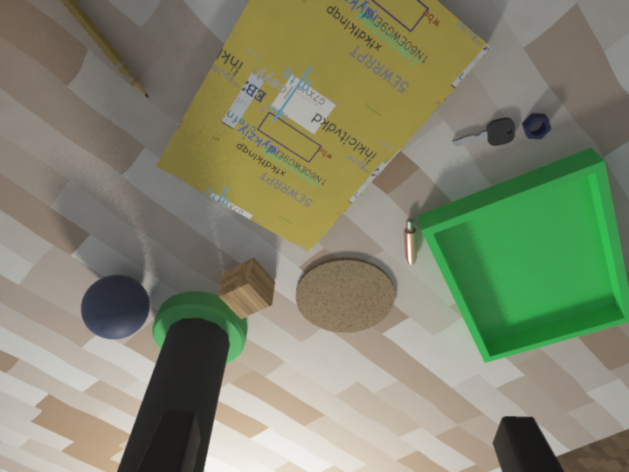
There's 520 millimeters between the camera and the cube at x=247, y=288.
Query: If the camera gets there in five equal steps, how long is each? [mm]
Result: 104 millimeters
